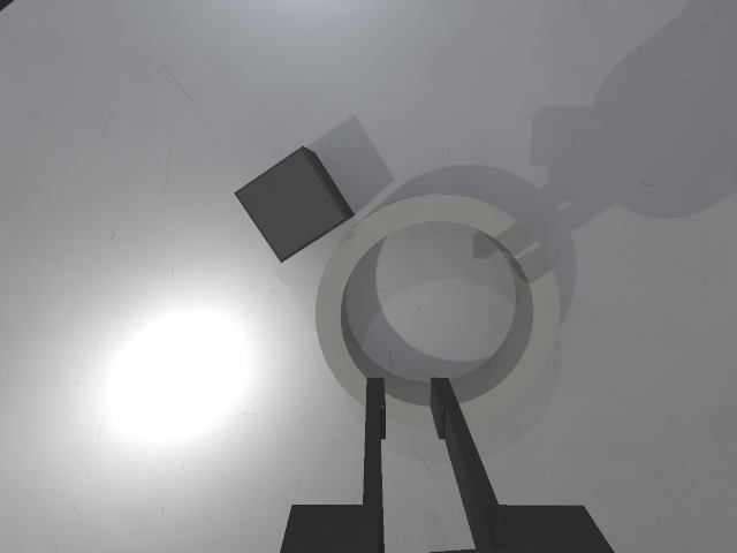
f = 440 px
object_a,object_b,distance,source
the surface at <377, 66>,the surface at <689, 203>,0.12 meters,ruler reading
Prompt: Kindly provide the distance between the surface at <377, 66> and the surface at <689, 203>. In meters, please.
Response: 0.12 m

